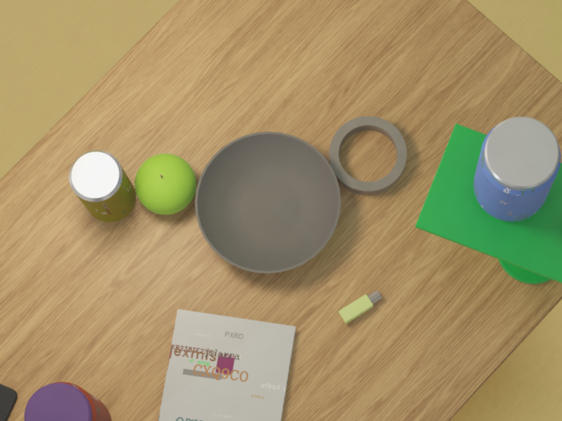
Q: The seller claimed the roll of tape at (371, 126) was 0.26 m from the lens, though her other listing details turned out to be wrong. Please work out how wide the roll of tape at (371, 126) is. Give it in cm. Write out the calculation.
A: Distance from the camera ≈ 207.1 cm
Edges: (329, 155), (406, 155)
Size in pixels = 406 - 329 = 77 px
Focal length ≈ 1600 px
Real size = distance from the camera * size in pixels / focal length = 207.1 * 77 / 1600 = 10.0 cm
